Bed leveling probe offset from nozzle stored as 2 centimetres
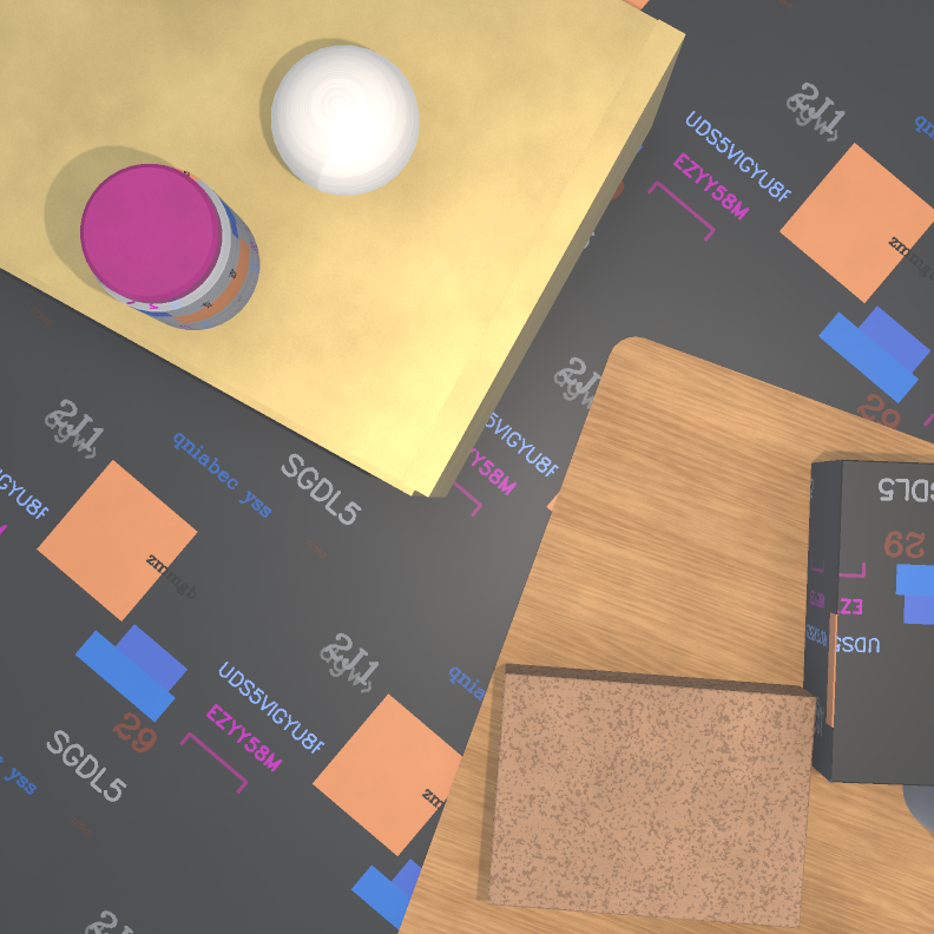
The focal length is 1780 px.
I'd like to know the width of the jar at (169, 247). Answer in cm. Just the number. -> 6.1
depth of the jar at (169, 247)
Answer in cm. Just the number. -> 74.7
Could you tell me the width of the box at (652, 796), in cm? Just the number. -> 17.6
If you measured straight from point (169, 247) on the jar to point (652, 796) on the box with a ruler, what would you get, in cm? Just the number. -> 44
